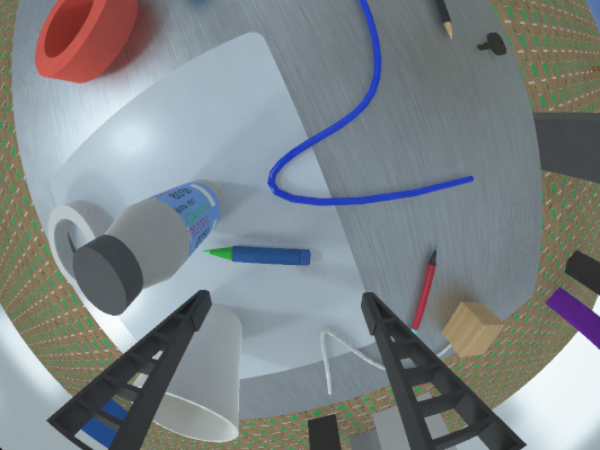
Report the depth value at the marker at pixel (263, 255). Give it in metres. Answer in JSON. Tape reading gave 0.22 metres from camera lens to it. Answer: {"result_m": 0.22}
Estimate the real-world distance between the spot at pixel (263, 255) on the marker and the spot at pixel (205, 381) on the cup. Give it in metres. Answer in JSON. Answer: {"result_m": 0.125}
